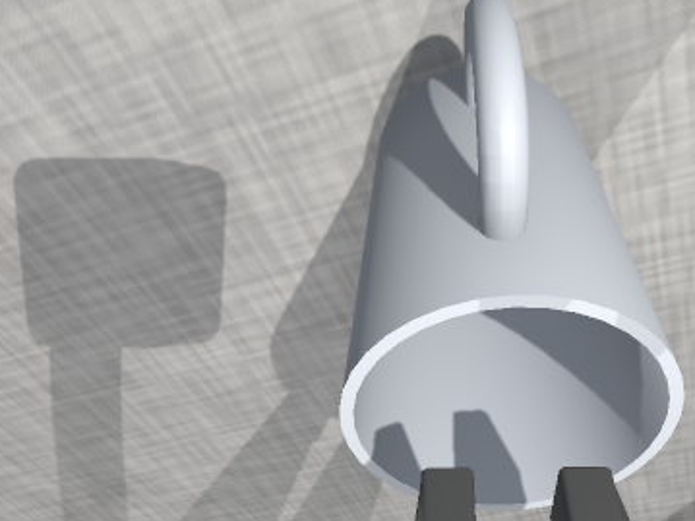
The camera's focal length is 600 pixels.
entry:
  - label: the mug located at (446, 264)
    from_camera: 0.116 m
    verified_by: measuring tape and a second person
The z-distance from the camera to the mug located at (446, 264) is 0.116 m.
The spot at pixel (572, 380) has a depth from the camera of 0.162 m.
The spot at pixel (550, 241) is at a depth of 0.116 m.
